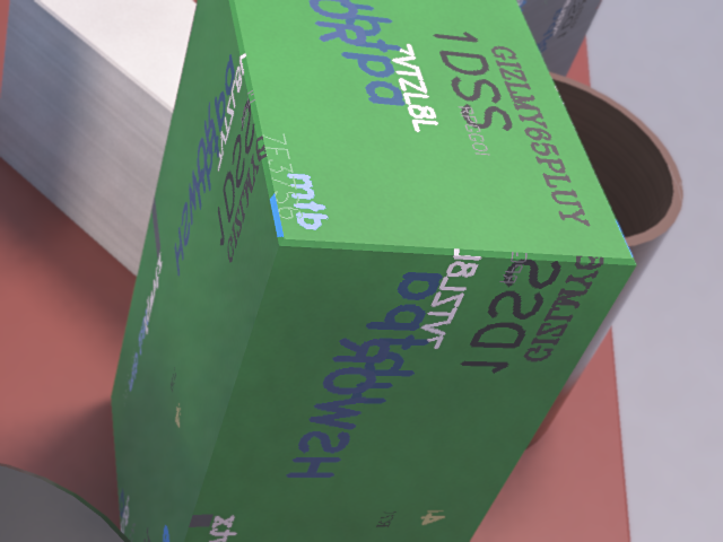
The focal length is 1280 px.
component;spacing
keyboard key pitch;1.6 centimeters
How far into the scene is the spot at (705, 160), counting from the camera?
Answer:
202 centimeters
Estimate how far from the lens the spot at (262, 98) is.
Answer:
23 centimeters
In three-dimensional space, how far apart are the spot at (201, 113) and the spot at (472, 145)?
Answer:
6 centimeters
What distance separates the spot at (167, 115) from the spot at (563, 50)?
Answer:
19 centimeters
